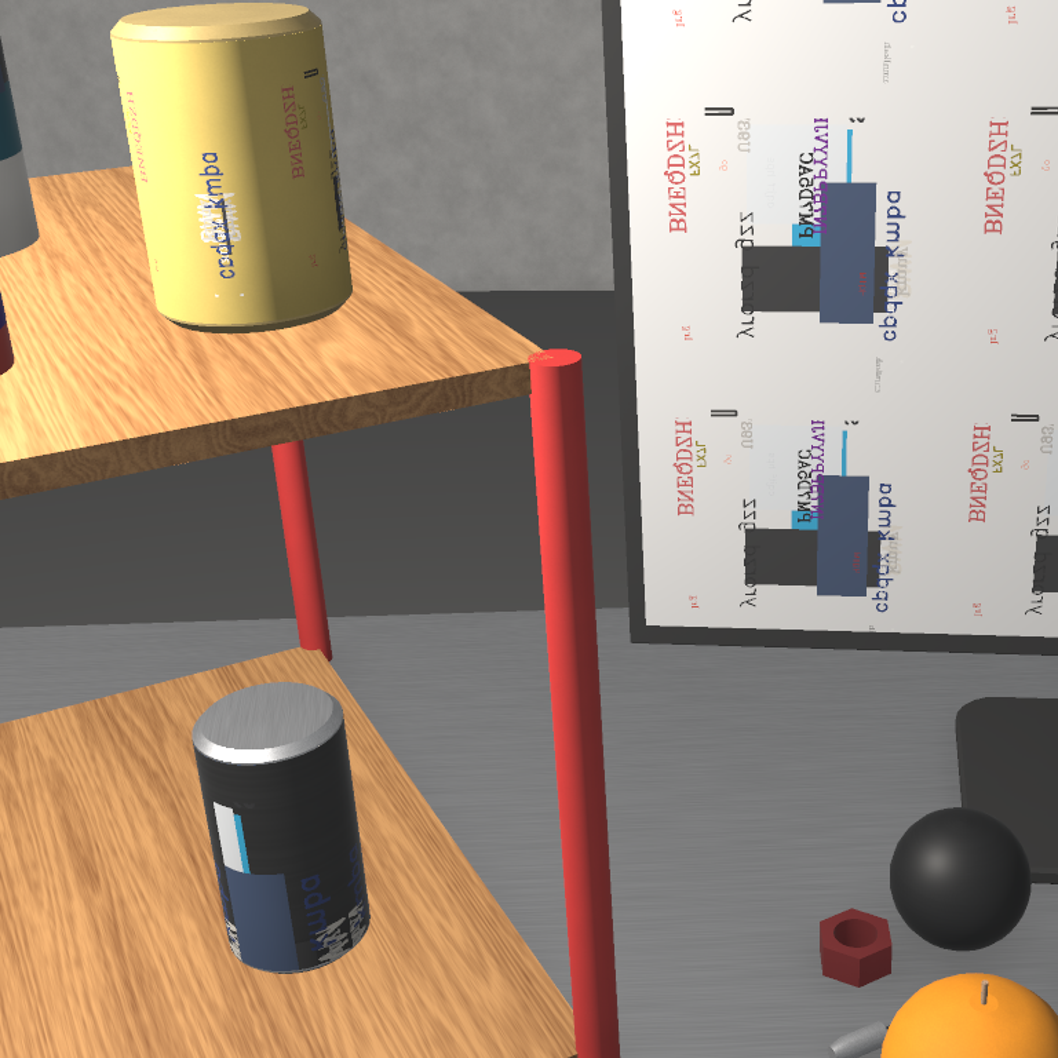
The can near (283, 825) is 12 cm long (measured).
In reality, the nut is 3 cm wide.
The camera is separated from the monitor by 70.3 cm.
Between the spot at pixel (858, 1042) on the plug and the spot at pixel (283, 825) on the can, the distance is 24.3 cm.
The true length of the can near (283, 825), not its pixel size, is 12 cm.
